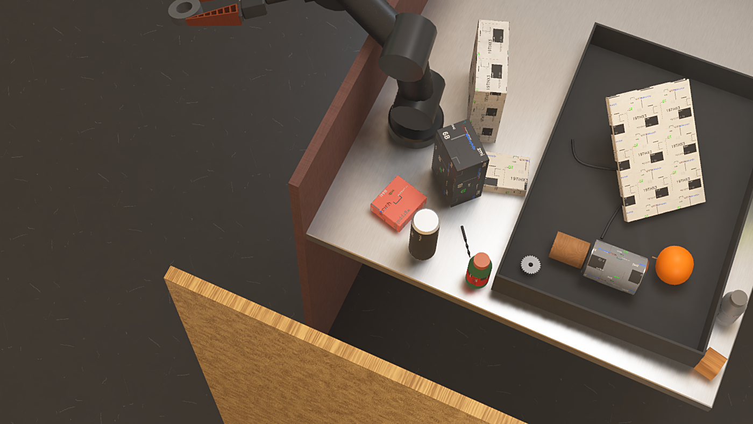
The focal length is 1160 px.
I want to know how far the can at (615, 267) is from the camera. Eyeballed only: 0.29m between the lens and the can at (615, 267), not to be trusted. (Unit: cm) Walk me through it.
Real size ≈ 11.2 cm
Edge pixels: (586, 256), (644, 278)
Size in the image = √((644 − 586)² + (278 − 256)²) = 62 px
Distance = focal length × real size ÷ size in the image = 1160 × 11.2 ÷ 62 = 209.5 cm
